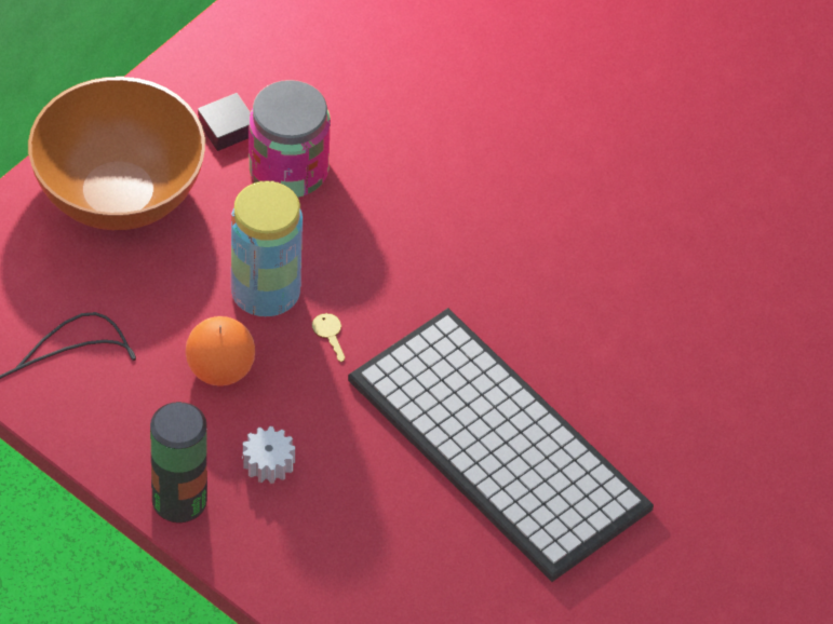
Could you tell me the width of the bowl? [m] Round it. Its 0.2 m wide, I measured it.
0.2 m
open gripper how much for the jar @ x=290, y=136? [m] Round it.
0.1 m
